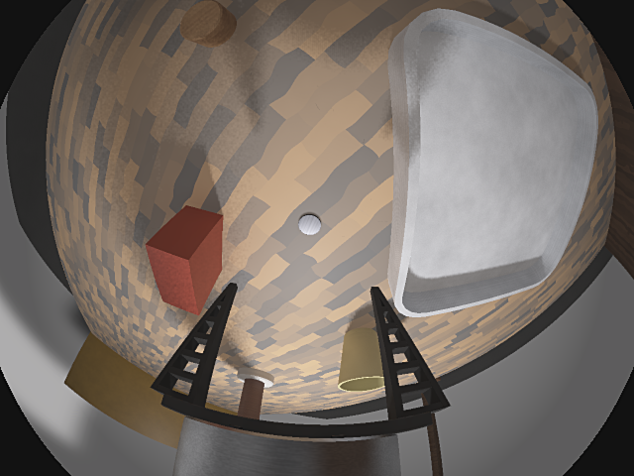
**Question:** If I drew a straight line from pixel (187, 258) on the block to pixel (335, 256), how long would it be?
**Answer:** 13.5 cm.

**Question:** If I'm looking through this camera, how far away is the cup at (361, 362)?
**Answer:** 23 cm.

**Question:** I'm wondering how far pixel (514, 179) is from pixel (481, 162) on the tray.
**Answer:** 5.6 cm.

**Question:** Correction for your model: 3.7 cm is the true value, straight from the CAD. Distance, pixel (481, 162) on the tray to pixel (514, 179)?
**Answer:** 3.7 cm.

